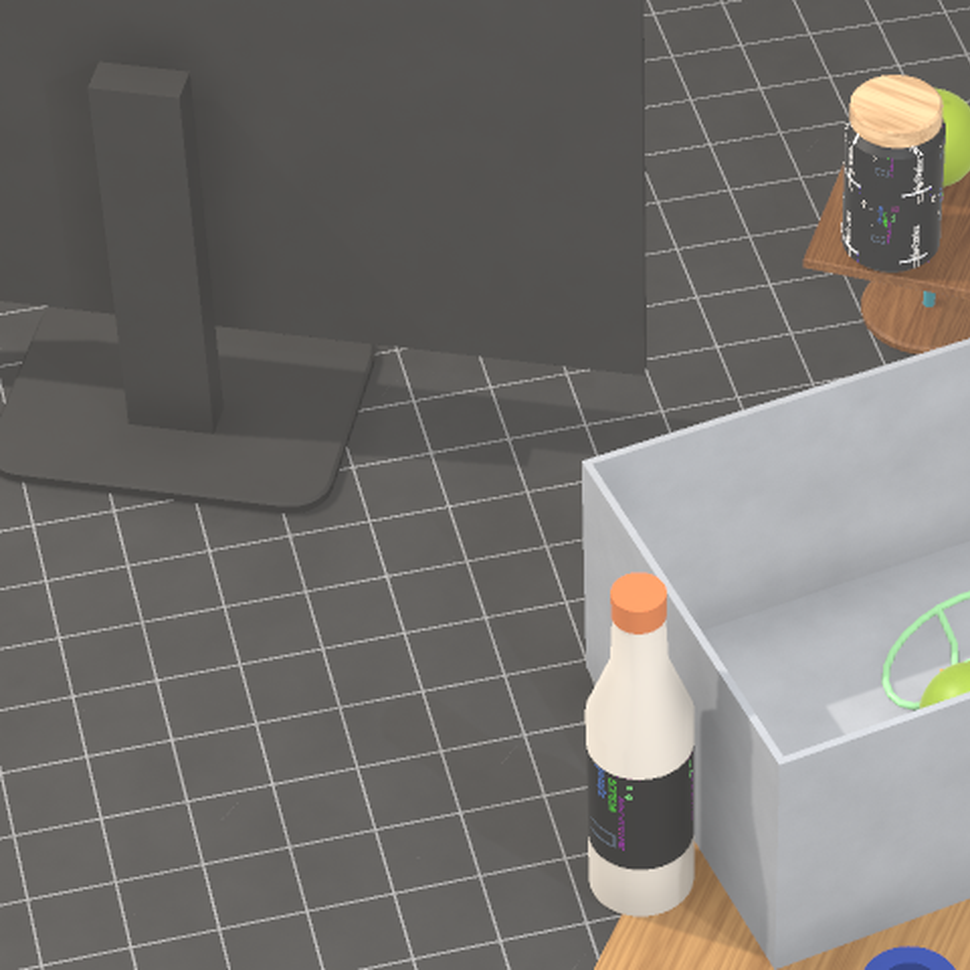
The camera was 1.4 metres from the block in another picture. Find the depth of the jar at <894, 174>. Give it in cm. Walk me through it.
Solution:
Actual size ≈ 12.4 cm
Endpoints: (890, 272), (897, 76)
Apparent size = √((897 − 890)² + (272 − 76)²) = 196 px
Focal length ≈ 4310 px
Distance from the camera = focal length × actual size / apparent size = 4310 × 12.4 / 196 = 272.7 cm
